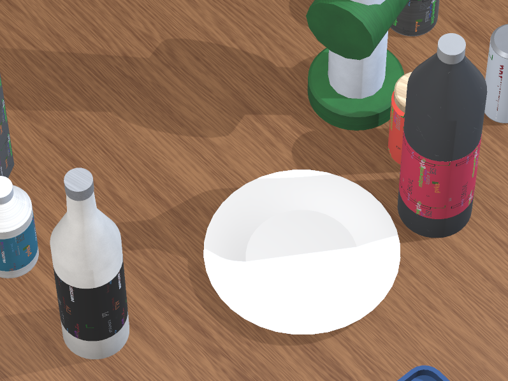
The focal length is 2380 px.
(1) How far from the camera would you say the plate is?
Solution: Somewhere near 2.76 meters.
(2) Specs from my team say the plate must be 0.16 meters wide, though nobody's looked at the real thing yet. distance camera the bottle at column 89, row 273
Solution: About 2.53 meters from the camera.
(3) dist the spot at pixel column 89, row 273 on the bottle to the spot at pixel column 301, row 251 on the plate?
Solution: roughly 0.32 meters
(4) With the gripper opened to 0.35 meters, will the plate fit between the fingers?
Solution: Yes
